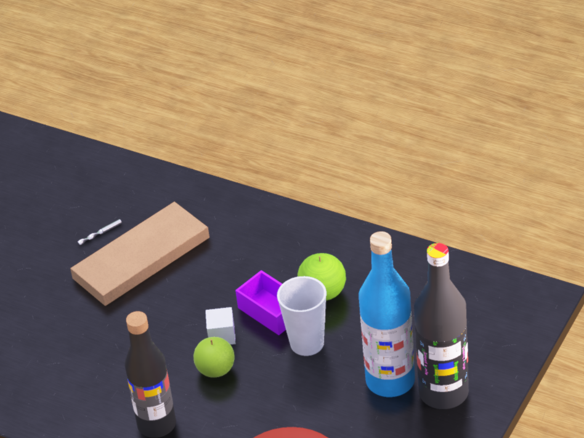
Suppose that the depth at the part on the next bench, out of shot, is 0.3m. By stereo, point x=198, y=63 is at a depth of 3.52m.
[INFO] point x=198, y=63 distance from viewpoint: 3.52m
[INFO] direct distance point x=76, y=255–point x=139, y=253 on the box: 0.08m
